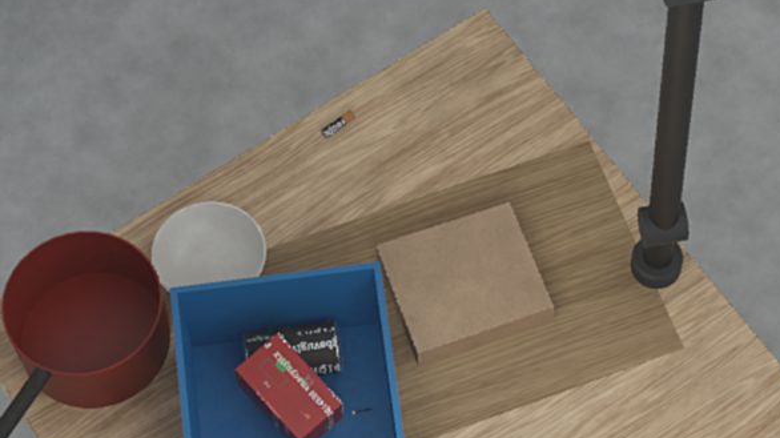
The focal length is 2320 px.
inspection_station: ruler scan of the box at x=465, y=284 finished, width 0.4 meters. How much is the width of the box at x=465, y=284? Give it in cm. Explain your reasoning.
Real size = 40.0 cm (your figure)
No estimate is needed, so the answer is 40.0 cm.
